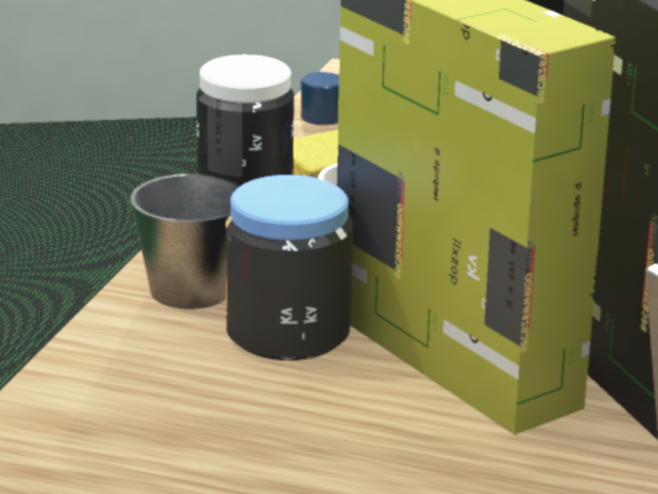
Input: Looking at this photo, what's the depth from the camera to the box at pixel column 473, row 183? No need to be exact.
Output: approx. 125 cm
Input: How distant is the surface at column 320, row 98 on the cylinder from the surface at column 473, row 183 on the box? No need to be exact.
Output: approx. 53 cm
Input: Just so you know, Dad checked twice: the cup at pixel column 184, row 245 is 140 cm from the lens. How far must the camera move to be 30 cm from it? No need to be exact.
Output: 110 cm
